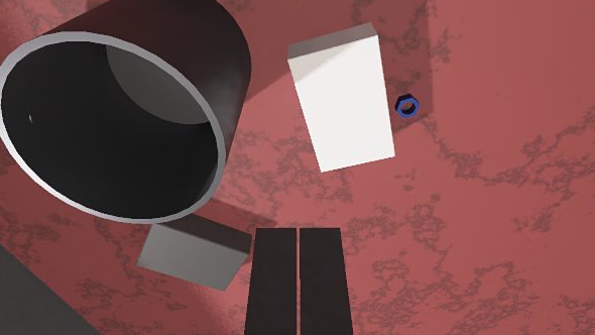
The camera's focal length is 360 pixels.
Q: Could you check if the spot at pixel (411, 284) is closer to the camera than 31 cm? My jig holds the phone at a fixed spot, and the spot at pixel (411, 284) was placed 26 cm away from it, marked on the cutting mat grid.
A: yep
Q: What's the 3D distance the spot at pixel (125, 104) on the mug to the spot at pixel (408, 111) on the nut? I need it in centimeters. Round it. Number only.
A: 13
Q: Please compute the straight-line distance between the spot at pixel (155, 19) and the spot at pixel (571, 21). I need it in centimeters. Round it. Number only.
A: 17
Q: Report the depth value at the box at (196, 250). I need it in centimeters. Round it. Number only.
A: 22
